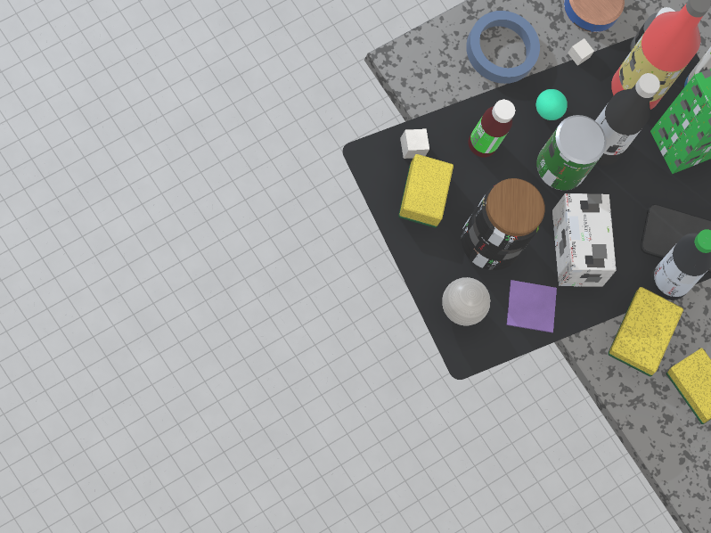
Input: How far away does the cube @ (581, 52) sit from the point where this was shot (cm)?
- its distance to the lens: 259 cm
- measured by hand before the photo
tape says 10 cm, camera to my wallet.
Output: 259 cm
